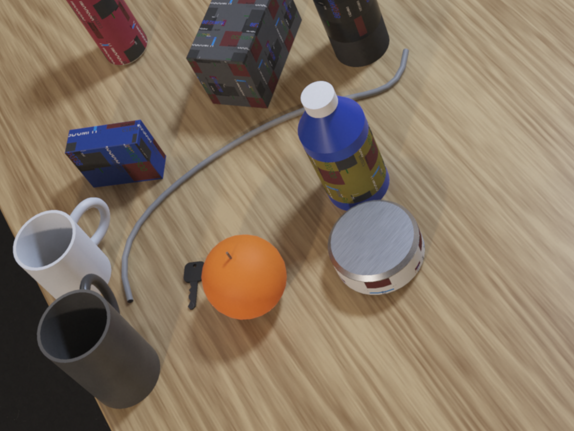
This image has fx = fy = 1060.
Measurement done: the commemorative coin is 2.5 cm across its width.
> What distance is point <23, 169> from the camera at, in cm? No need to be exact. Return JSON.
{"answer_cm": 118}
